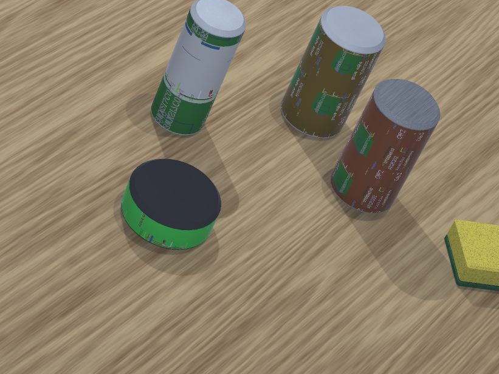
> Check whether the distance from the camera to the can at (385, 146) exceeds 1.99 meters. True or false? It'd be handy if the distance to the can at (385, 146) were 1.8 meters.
False.
